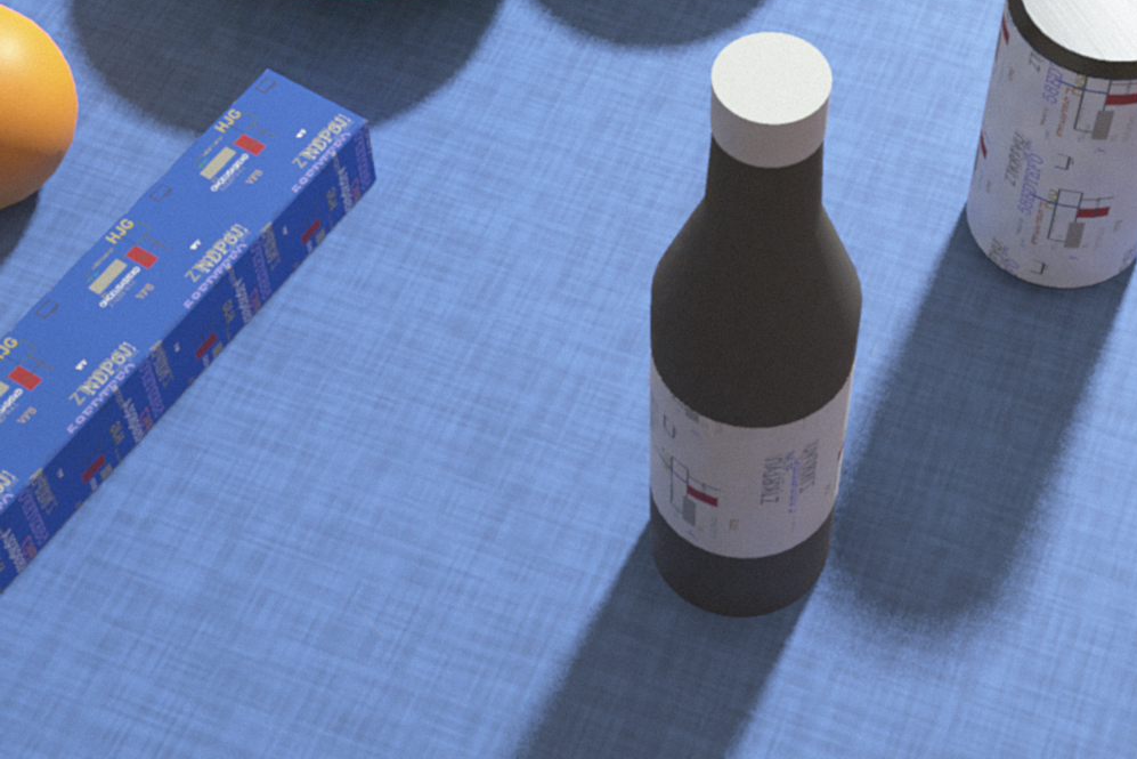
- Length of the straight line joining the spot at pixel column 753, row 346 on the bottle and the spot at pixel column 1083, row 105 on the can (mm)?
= 174
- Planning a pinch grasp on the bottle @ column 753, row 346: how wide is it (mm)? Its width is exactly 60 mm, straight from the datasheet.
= 60
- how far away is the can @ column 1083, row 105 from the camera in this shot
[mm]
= 752
